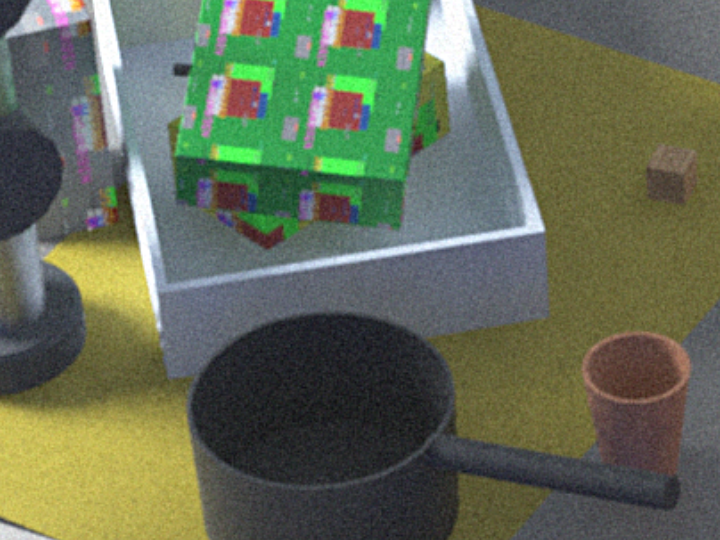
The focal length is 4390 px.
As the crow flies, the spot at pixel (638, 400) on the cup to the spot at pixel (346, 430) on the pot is 0.22 m.
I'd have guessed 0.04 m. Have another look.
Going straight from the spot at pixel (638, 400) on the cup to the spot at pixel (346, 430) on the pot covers 0.22 m.
